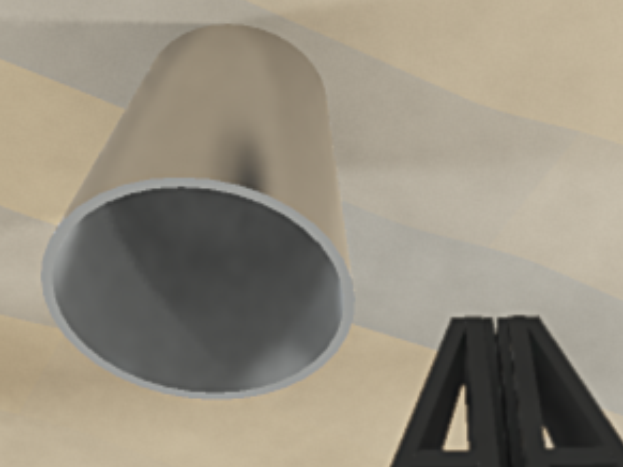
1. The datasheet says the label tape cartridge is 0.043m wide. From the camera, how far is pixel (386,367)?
0.478m.
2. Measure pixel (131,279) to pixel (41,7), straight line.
0.088m.
